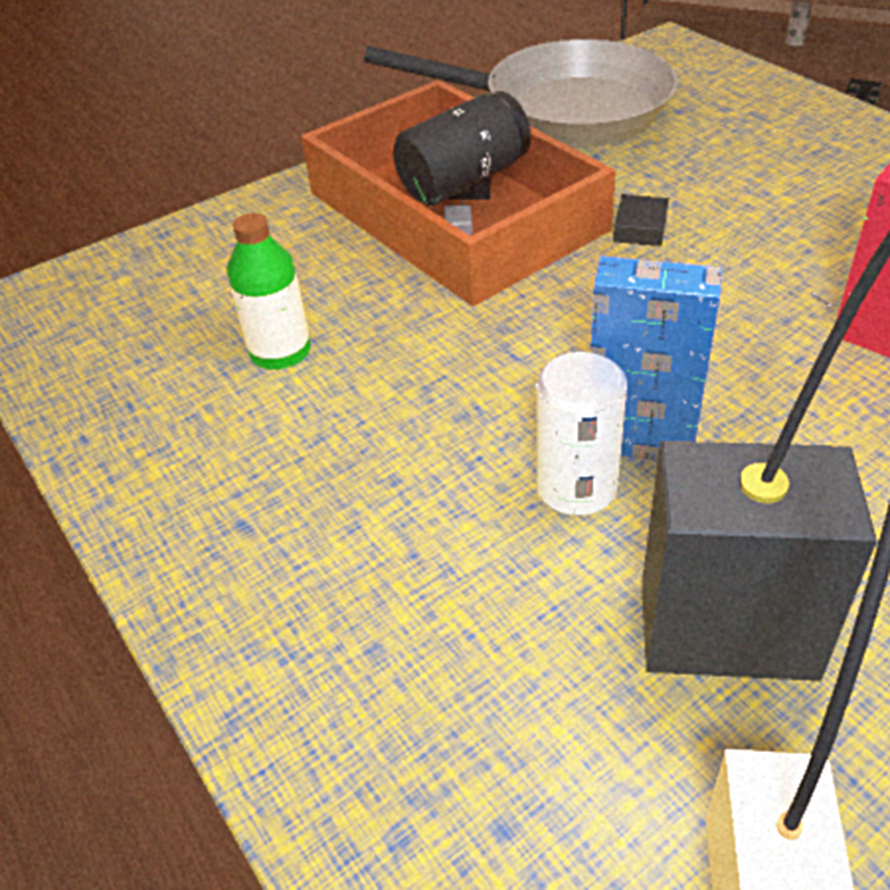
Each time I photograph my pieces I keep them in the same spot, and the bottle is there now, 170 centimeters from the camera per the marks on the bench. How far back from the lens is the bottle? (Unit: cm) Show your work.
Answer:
Distance from the camera = 170.0 cm (from the question)
No estimate is needed, so the answer is 170.0 cm.
